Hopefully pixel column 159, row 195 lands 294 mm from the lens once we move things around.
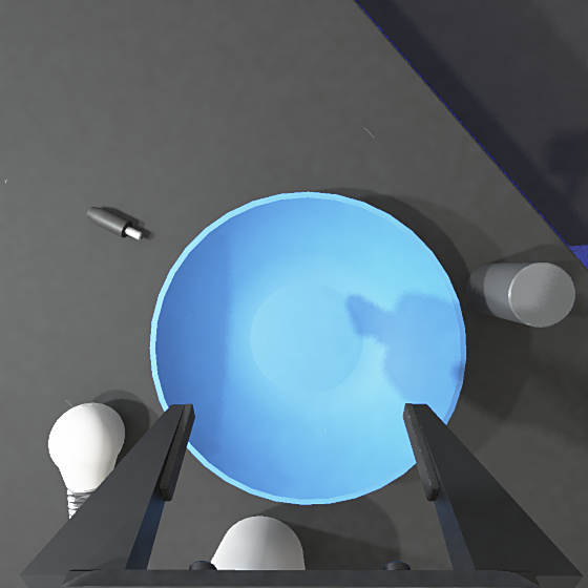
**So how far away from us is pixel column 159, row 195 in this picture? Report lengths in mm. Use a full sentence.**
Pixel column 159, row 195 sits 263 mm from the camera.

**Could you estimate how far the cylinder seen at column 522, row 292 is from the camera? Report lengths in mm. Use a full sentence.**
The depth at the cylinder seen at column 522, row 292 is 200 mm.

